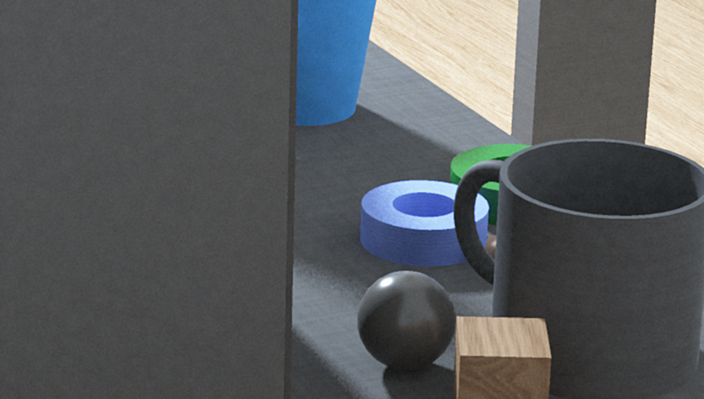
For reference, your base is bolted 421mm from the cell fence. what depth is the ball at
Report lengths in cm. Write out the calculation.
Physical size ≈ 4.2 cm
Edge pixels: (357, 320), (455, 320)
Size in pixels = 455 − 357 = 98 px
Focal length ≈ 2420 px
Distance from the camera = focal length × physical size ÷ size in pixels = 2420 × 4.2 ÷ 98 = 103.7 cm
